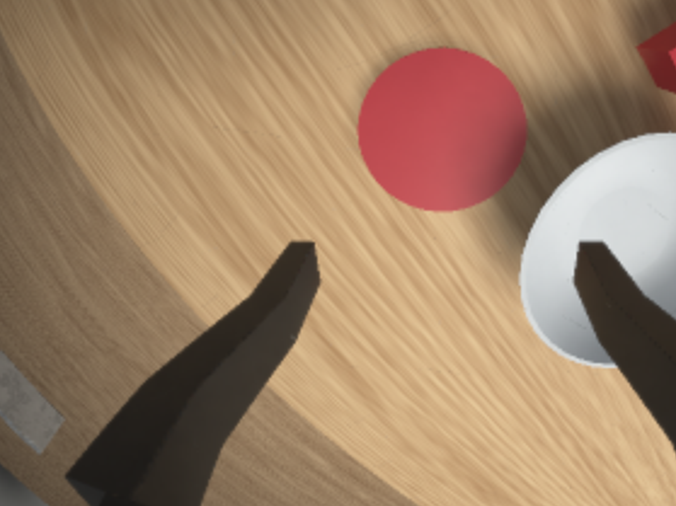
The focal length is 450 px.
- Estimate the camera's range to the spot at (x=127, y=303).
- 1.52 m
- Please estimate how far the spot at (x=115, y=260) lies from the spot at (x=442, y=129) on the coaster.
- 1.469 m
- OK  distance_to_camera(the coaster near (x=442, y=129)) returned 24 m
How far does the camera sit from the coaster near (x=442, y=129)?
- I think there's been a mix-up: it looks like 0.226 m, not 24 m.
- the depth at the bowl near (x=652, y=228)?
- 0.224 m
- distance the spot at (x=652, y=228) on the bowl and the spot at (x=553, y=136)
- 0.09 m
